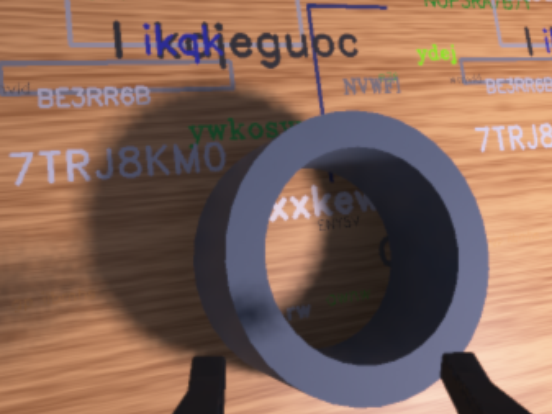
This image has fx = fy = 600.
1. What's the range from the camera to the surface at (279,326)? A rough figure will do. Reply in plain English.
0.2 m.
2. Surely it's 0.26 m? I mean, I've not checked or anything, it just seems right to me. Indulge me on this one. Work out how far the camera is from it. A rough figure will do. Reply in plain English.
Approximately 0.2 m.
